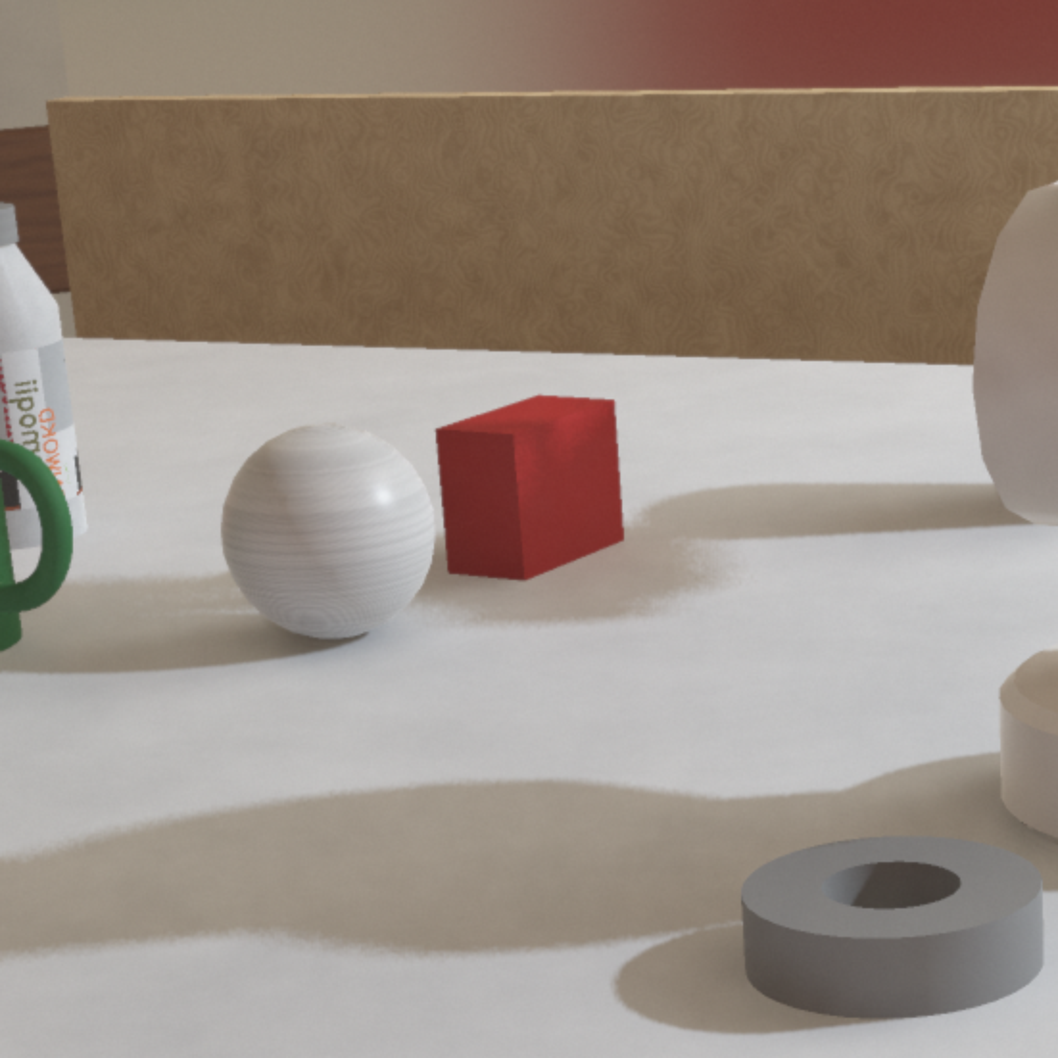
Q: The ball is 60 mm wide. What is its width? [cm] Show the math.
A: Real span = 6.0 cm (from the question)
There's nothing to calculate: the width is 6.0 cm.
